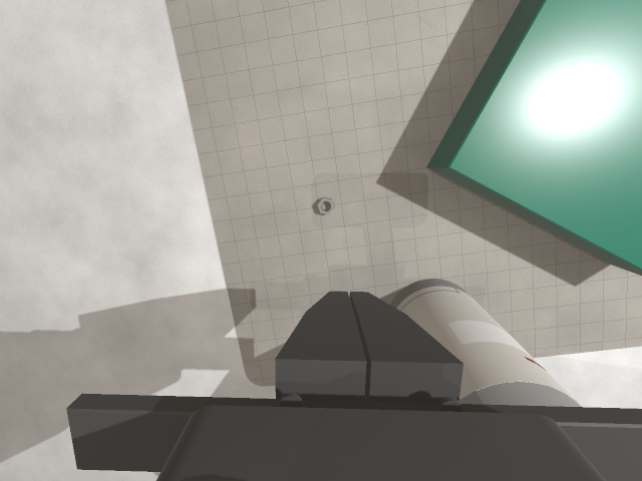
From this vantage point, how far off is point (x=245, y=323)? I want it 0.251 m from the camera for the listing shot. approximately 0.248 m
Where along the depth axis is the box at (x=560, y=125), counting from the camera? approximately 0.171 m
